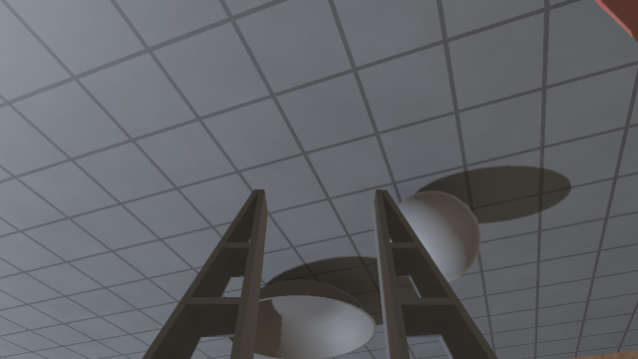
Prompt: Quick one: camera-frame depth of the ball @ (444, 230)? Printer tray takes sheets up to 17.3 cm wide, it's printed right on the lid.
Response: The ball @ (444, 230) has a depth from the camera of 27.4 cm.

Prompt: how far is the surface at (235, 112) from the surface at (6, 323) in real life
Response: In the real scene, the surface at (6, 323) and the surface at (235, 112) are separated by 43.6 cm, point to point.

